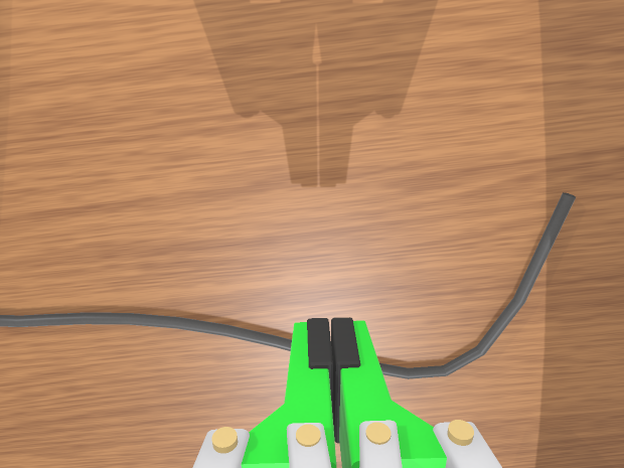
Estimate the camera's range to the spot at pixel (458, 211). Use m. About 0.169 m.
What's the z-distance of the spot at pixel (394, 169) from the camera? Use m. About 0.163 m.
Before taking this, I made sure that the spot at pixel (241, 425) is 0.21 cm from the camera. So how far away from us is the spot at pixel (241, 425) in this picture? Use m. Roughly 0.208 m. The 0.21 cm figure must have the wrong number or unit.
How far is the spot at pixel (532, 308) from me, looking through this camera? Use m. About 0.186 m.
